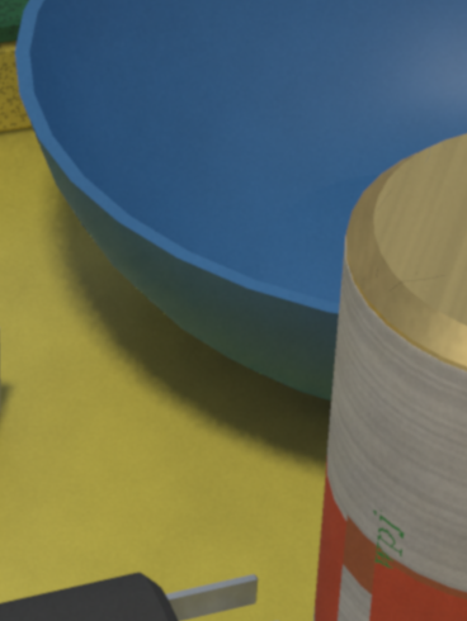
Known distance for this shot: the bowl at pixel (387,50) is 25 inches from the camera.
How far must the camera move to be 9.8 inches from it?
15.2 inches
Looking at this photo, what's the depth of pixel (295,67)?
24.8 inches
